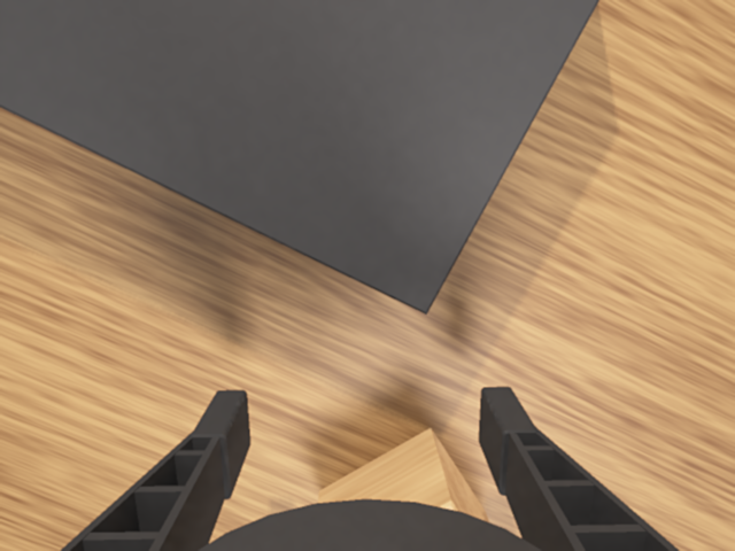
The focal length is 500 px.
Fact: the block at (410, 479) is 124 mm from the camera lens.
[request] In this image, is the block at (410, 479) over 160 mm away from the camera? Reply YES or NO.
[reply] NO
